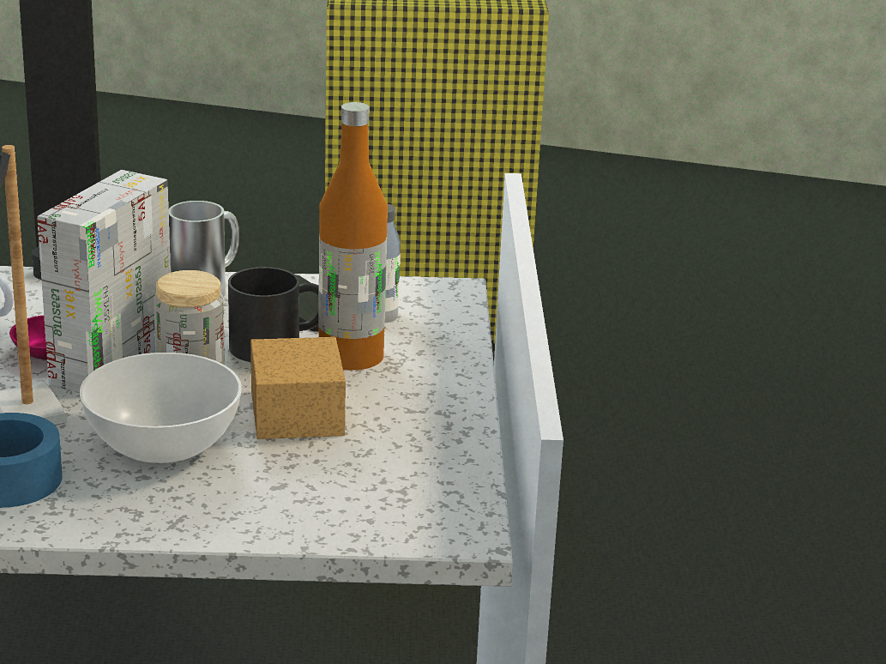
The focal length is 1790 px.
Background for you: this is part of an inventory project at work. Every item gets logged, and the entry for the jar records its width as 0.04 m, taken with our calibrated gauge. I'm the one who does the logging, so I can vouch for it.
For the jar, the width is 0.04 m.
